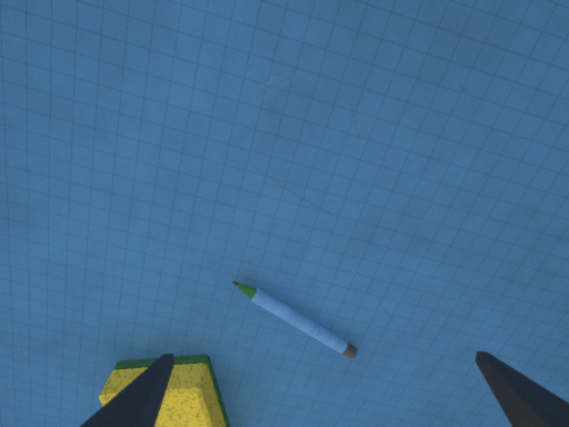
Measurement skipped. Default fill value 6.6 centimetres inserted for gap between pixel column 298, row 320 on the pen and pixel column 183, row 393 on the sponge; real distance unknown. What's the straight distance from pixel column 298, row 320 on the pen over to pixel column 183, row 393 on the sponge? 7.7 centimetres
